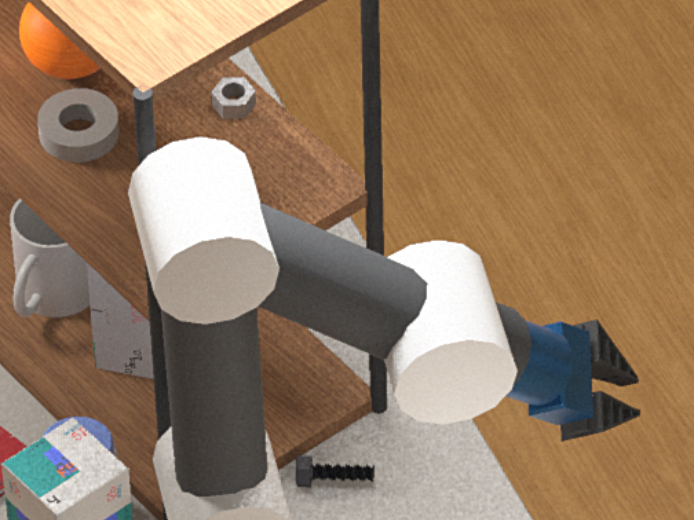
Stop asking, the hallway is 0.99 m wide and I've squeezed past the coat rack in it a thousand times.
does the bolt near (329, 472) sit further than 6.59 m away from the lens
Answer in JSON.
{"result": false}
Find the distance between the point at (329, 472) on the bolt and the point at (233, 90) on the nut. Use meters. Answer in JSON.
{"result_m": 0.34}
